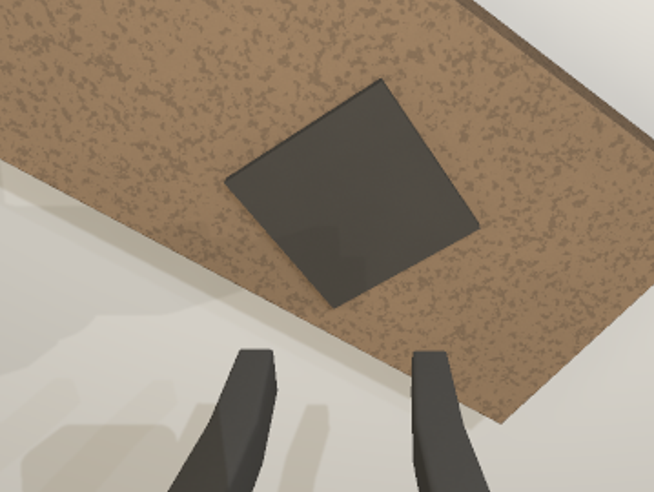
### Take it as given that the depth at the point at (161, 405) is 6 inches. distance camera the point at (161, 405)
6 inches

